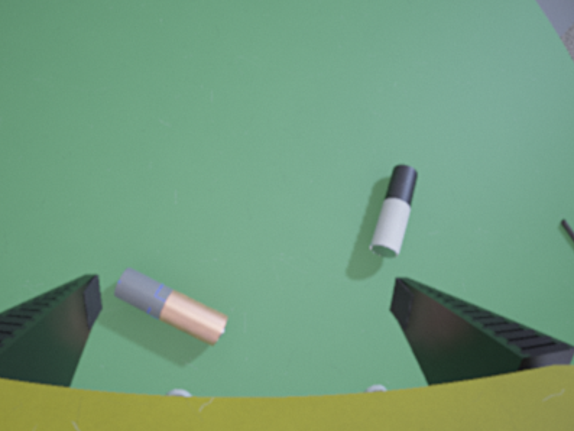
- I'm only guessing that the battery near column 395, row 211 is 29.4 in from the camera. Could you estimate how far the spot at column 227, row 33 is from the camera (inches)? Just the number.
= 13.3
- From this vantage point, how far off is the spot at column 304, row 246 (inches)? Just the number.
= 11.2
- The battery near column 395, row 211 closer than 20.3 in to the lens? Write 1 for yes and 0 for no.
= 1
